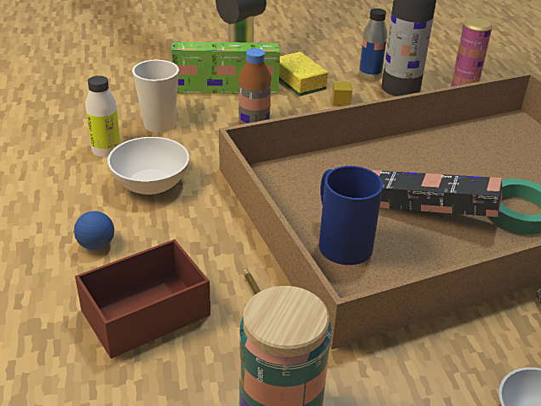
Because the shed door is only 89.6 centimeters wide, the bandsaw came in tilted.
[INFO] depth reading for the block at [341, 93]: 129.5 centimeters
